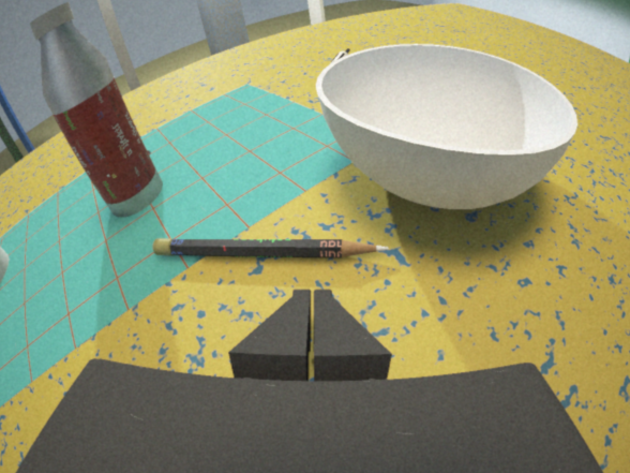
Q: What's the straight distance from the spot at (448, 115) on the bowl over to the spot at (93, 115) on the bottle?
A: 262 millimeters
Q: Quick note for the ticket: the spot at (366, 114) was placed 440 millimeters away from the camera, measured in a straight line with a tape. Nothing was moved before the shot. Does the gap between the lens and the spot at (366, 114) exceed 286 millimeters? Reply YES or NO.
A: YES
